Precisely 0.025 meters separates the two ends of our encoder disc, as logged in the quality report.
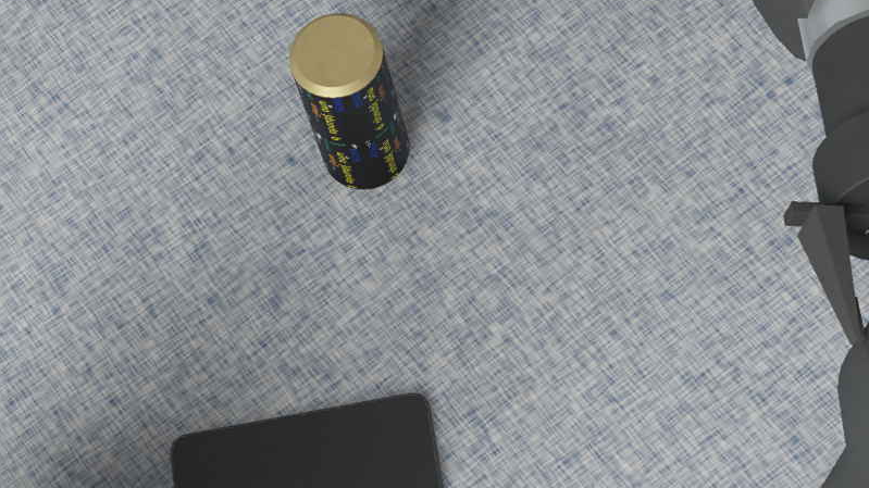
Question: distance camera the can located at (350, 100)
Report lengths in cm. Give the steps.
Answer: Actual span ~ 5.2 cm
Edges: (307, 115), (394, 87)
Span in pixels = sqrt((394 - 307)**2 + (115 - 87)**2) = 91 px
Focal length ~ 2600 px
Distance = focal length * actual span / span in pixels = 2600 * 5.2 / 91 = 148.6 cm
